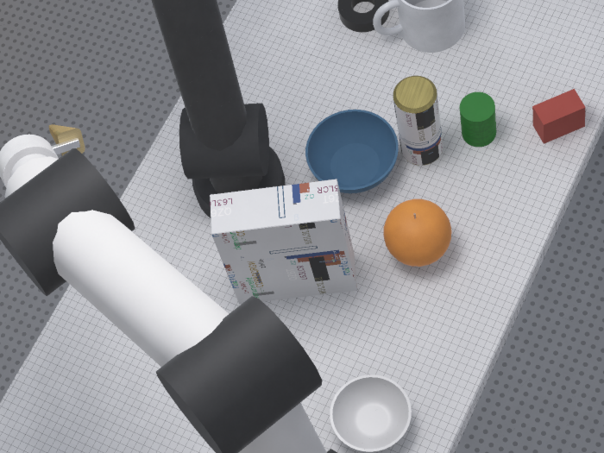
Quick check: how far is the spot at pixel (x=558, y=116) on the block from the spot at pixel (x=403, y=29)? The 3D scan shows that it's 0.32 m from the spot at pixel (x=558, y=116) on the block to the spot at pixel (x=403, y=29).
0.32 m

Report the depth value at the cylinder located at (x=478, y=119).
2.52 m

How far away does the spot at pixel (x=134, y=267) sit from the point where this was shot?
1.95 m

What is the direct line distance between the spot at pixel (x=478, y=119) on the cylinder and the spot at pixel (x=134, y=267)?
0.79 m

